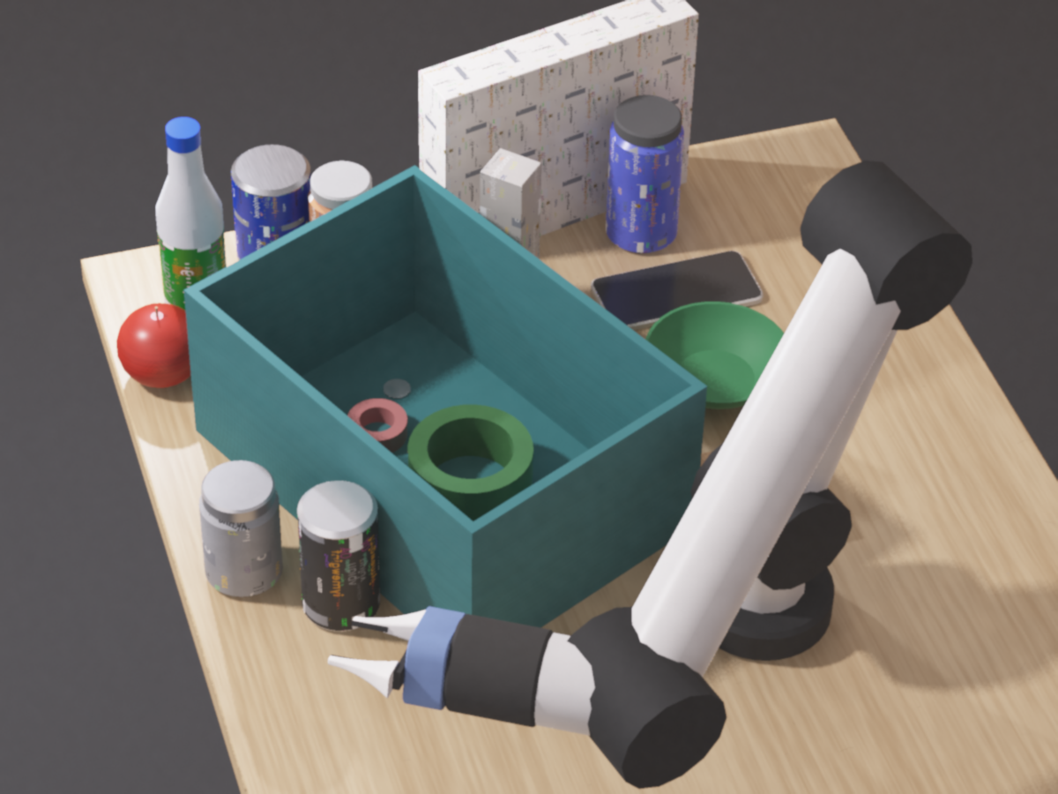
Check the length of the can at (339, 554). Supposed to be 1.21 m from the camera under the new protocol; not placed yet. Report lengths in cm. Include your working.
Depth: about 248.0 cm
Opposite edges: (336, 481), (340, 631)
Size in pixels = sqrt((340 - 336)^2 + (631 - 481)^2) = 150 px
Focal length: about 2970 px
Actual size = depth * size in pixels / focal length = 248.0 * 150 / 2970 = 12.5 cm
